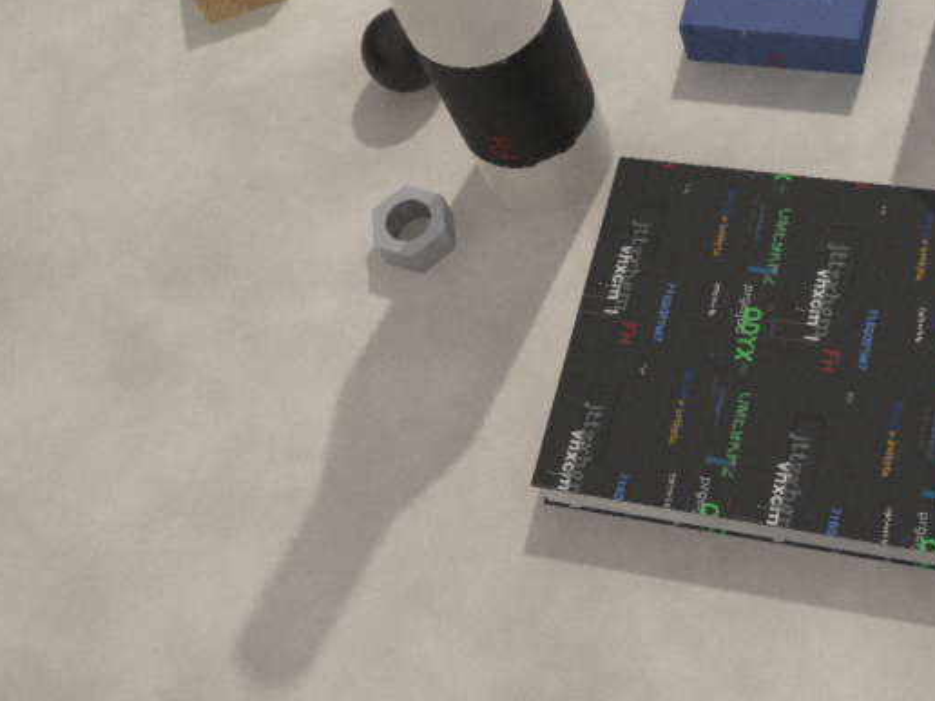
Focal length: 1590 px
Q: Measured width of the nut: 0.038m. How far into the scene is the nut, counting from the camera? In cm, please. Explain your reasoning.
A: Actual span ≈ 3.8 cm, as given
Edge pixels: (381, 253), (446, 204)
Span in pixels = sqrt((446 - 381)^2 + (253 - 204)^2) = 81 px
Distance from the camera = focal length * actual span / span in pixels = 1590 * 3.8 / 81 = 74.6 cm
